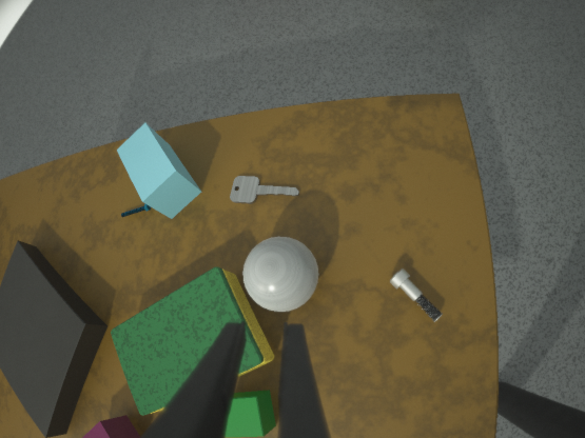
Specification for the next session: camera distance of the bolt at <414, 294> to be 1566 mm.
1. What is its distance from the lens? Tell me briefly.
Roughly 195 mm.
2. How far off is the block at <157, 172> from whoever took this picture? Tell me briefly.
237 mm, roughly.
